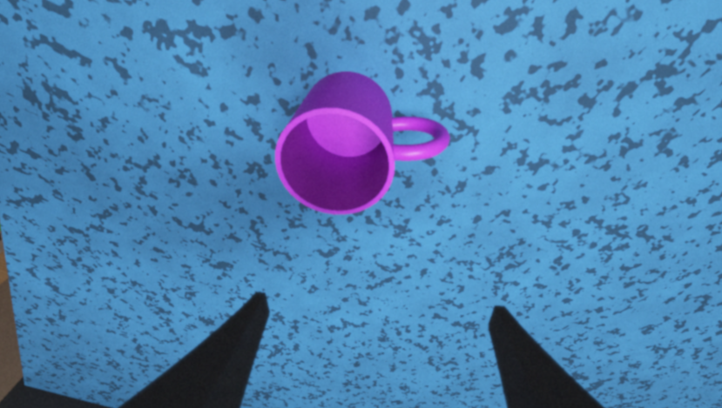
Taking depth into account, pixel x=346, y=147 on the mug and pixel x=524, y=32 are 15 cm apart.
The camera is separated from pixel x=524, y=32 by 22 cm.
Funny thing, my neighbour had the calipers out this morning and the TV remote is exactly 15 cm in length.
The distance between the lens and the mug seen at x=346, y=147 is 27 cm.
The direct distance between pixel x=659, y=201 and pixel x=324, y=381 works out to 48 cm.
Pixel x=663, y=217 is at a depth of 29 cm.
